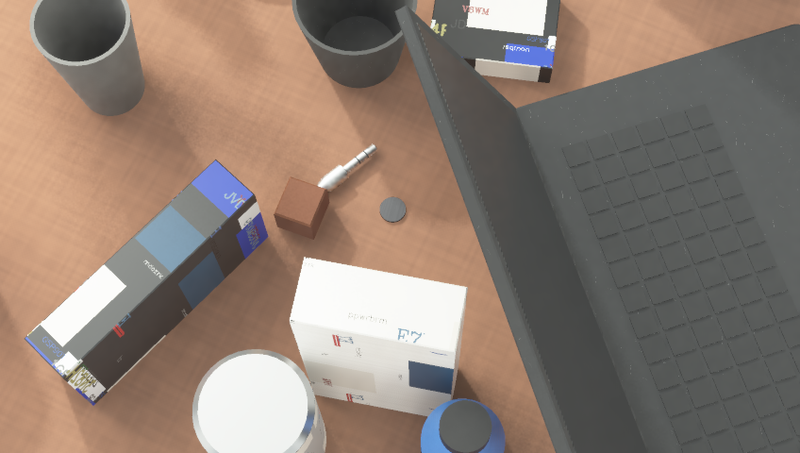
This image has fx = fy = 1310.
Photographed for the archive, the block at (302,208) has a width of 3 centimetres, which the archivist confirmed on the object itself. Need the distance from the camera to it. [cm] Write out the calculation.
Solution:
True size ≈ 3.0 cm, as given
Edge pixels: (280, 198), (322, 216)
Size in pixels = √((322 − 280)² + (216 − 198)²) = 46 px
Distance = focal length × true size ÷ size in pixels = 1310 × 3.0 ÷ 46 = 85.4 cm
